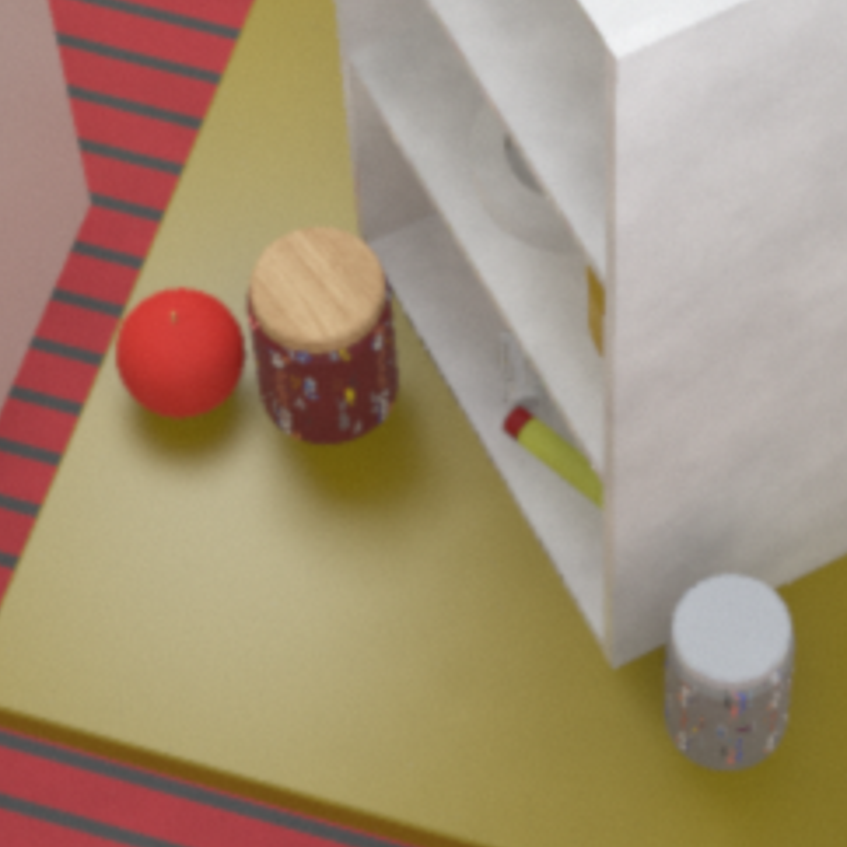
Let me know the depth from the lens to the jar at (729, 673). 2.09 meters
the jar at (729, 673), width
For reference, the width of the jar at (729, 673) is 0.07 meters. 0.07 meters
